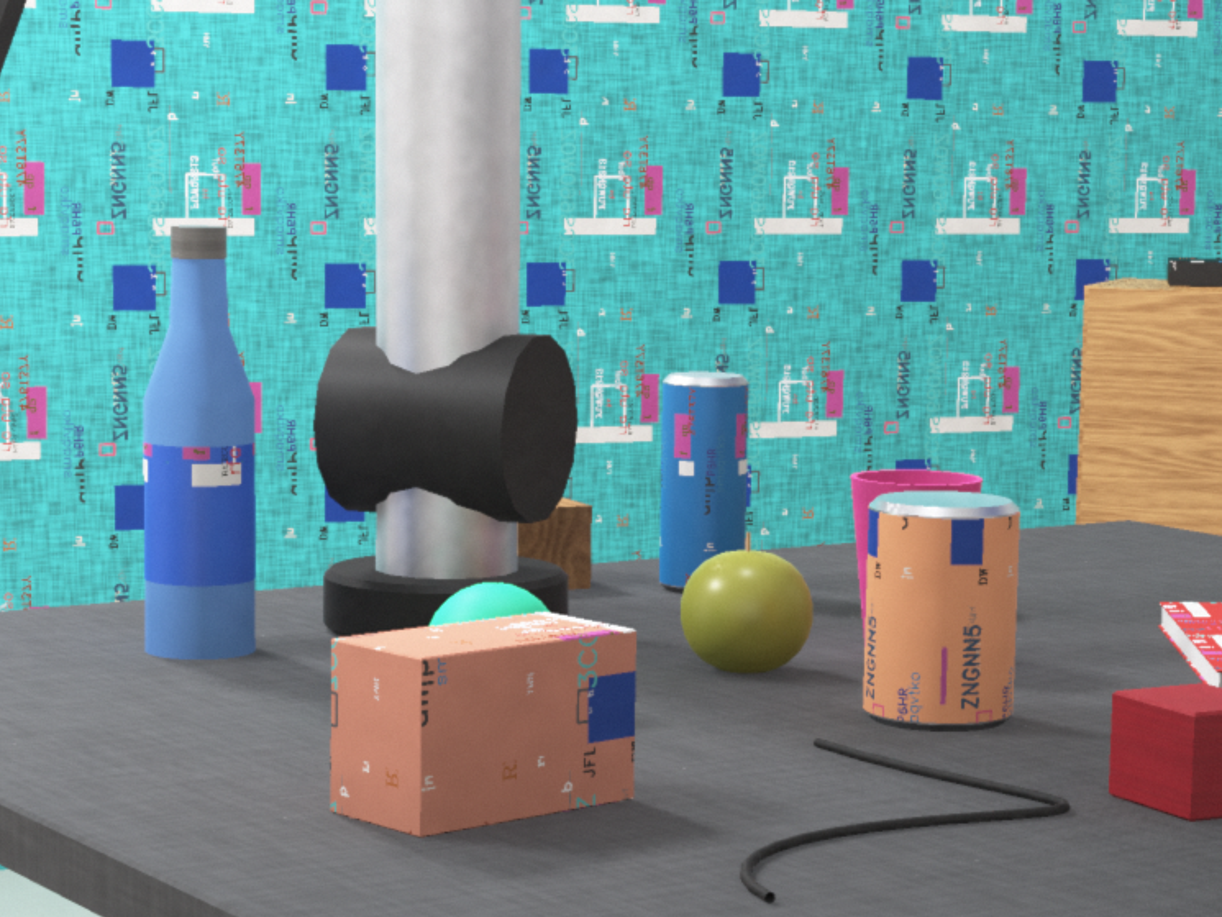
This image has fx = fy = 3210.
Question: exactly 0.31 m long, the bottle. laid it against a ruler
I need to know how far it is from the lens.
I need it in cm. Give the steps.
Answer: Physical size = 31.0 cm, as given
Edges: (200, 225), (200, 658)
Size in the image = 658 - 225 = 433 px
Distance from the camera = focal length × physical size / size in the image = 3210 × 31.0 / 433 = 229.8 cm
